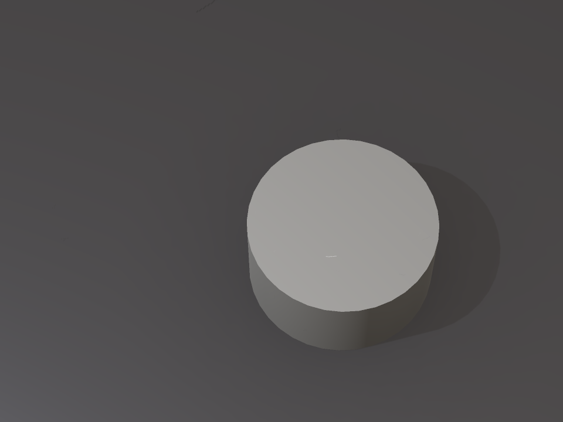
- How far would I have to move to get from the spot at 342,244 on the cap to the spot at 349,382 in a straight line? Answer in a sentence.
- It's about 40 millimeters.
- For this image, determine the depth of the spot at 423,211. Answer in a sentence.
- I'd estimate 436 millimeters.
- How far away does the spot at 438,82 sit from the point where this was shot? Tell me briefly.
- 486 millimeters from the camera.
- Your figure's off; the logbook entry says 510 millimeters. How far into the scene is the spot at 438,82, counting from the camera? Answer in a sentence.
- That's given as 510 millimeters.
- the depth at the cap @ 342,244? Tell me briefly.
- Depth: 452 millimeters.
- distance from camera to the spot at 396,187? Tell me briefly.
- 460 millimeters from the camera.
